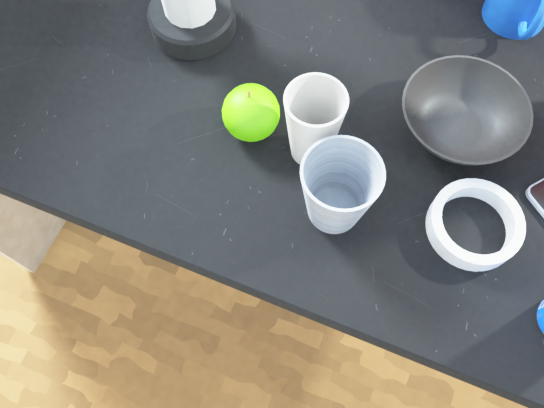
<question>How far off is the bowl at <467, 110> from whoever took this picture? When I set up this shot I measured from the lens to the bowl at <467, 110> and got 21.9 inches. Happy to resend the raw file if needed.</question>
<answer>You said it's 21.9 inches.</answer>
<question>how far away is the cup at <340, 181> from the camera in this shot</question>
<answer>20.1 inches from the camera.</answer>
